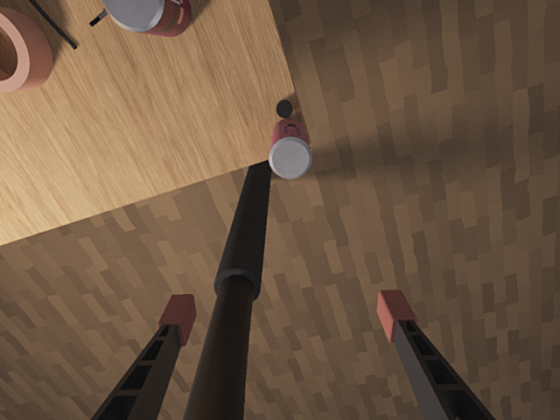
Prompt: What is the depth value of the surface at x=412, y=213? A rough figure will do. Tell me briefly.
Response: About 53 inches.

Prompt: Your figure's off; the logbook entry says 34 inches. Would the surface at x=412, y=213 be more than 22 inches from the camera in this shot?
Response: yep

